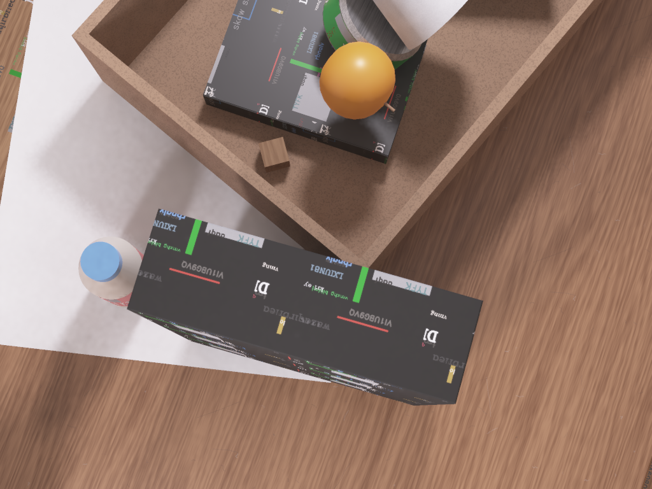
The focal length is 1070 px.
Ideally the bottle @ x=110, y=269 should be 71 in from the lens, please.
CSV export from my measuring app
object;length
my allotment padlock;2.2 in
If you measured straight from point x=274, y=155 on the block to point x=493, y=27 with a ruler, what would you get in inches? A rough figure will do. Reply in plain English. Around 9 in.
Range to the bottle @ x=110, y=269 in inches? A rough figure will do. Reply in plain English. 32 in or so.
